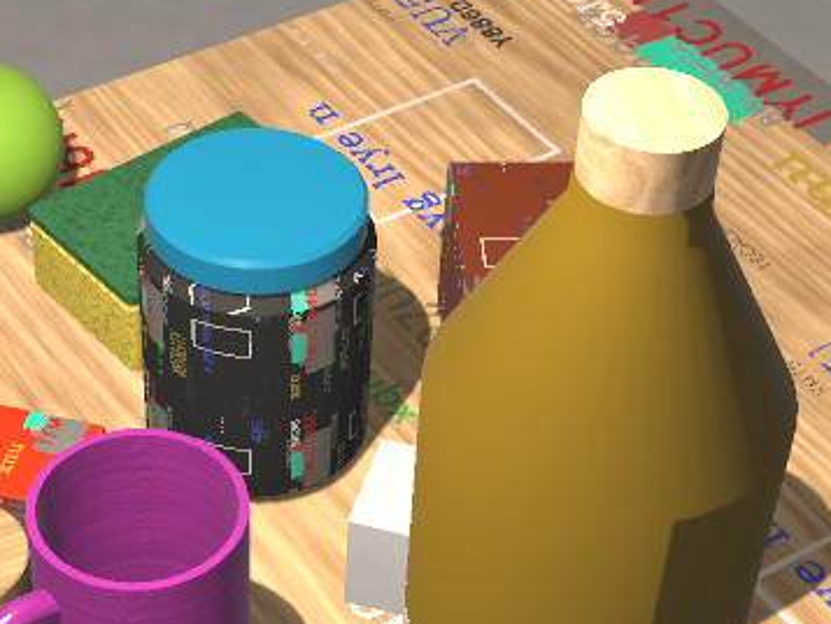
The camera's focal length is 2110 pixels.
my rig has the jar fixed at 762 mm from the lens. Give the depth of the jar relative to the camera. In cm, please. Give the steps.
Depth ~ 76.2 cm, as given
So the depth is 76.2 cm.
